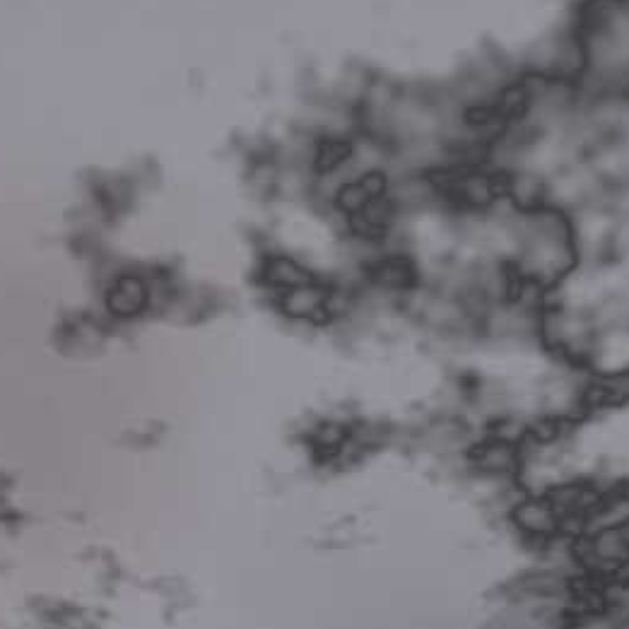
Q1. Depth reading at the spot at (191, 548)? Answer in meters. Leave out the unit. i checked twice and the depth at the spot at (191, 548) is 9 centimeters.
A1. 0.09

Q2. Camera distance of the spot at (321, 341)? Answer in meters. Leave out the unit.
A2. 0.077

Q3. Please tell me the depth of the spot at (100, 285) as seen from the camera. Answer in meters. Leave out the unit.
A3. 0.076

